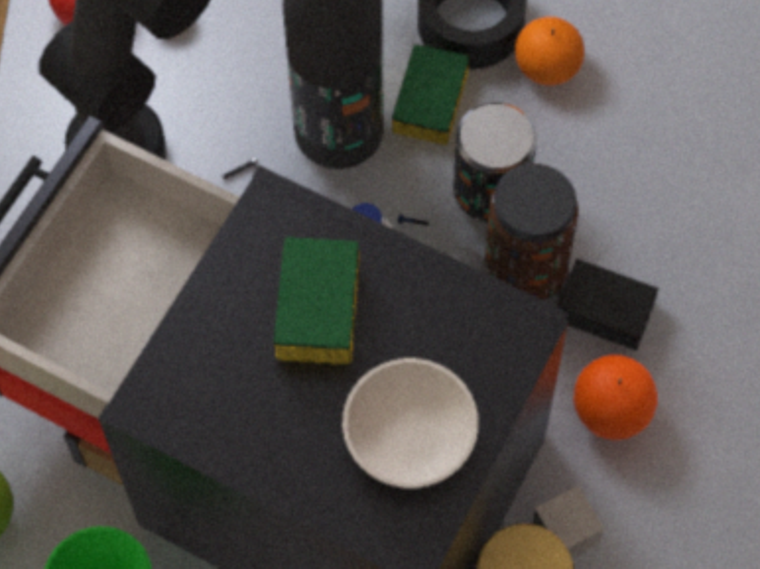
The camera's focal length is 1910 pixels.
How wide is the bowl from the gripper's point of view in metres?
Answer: 0.1 meters.
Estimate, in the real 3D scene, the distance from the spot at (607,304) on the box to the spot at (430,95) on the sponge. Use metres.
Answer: 0.27 meters.
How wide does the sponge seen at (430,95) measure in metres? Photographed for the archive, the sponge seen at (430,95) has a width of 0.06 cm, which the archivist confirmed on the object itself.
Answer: 0.06 cm can't be right. It looks like about 0.06 meters.
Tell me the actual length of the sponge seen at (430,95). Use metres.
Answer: 0.09 meters.
